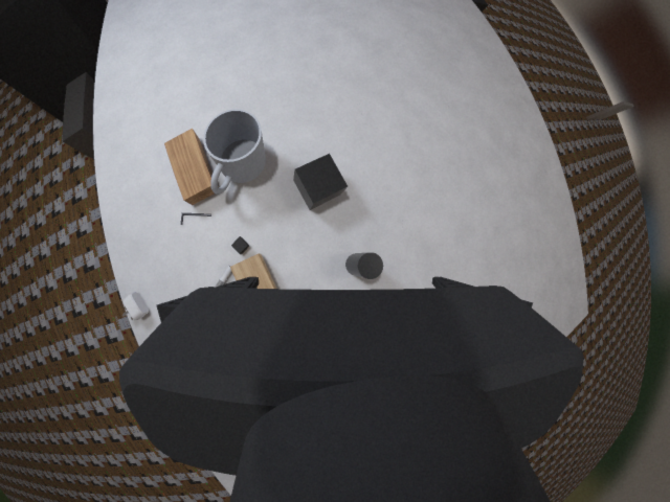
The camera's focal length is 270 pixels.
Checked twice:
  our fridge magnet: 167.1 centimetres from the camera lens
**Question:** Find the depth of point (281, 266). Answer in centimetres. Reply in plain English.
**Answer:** The depth is 44.4 centimetres.

